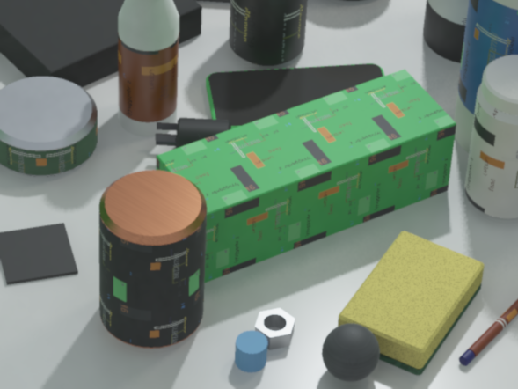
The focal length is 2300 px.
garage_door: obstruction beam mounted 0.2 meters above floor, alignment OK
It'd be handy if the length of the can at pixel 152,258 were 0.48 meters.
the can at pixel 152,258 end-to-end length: 0.13 meters
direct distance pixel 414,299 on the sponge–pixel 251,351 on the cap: 0.13 meters
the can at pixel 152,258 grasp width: 0.07 meters
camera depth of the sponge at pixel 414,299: 1.64 meters
